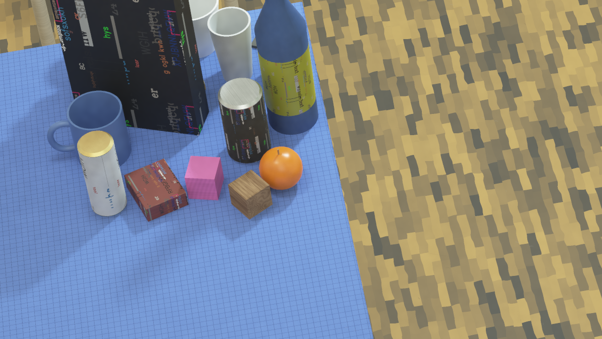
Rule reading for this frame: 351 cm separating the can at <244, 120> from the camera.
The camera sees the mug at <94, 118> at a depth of 363 cm.
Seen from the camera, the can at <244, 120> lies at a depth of 351 cm.
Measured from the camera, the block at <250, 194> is 348 cm away.
